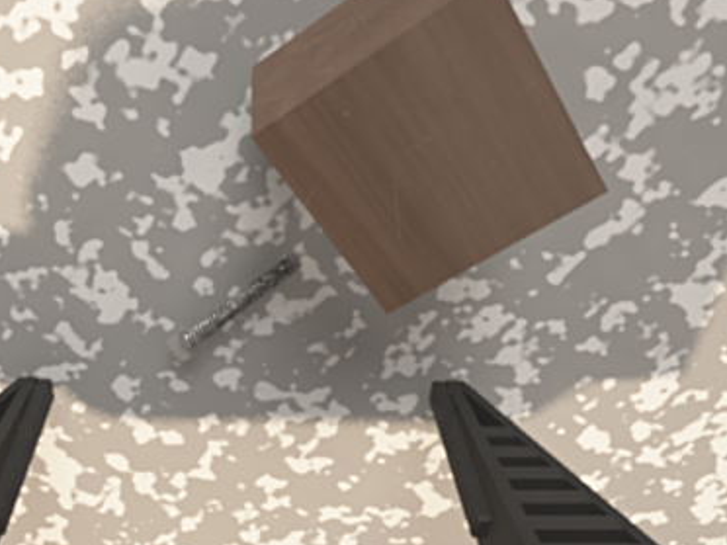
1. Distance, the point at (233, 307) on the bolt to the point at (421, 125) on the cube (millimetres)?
51 millimeters
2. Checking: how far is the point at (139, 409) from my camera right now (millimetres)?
120 millimeters
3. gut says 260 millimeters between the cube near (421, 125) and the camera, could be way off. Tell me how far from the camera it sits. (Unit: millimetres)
68 millimeters
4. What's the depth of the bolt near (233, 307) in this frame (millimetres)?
106 millimeters
